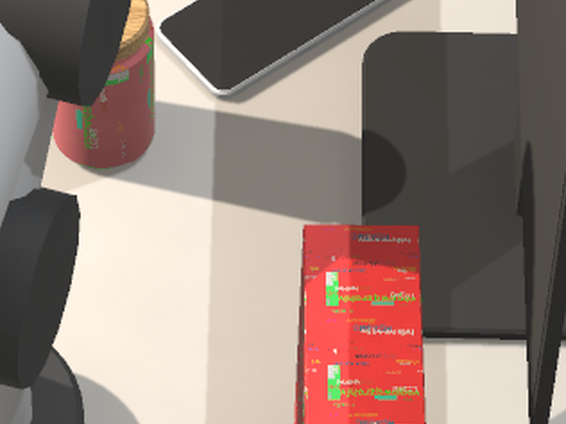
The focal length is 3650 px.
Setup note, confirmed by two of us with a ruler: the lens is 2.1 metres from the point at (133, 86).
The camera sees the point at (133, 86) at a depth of 2.1 metres.
